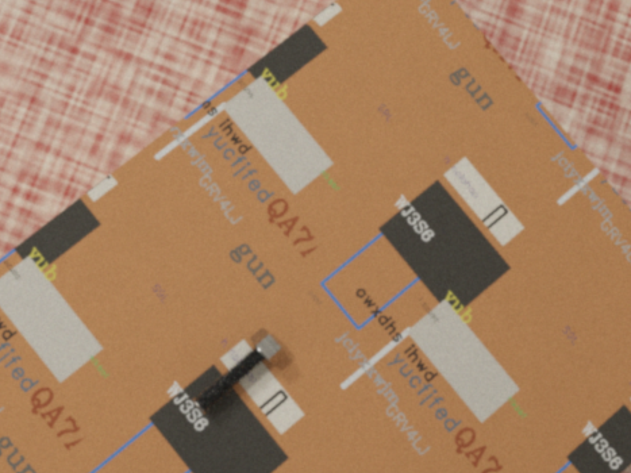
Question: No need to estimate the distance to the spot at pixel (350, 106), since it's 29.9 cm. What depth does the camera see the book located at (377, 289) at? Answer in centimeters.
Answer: approx. 29.3 cm

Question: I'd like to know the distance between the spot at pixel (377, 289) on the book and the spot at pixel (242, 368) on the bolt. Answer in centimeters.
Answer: approx. 5.4 cm

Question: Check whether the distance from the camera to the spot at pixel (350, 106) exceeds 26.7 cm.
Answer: yes

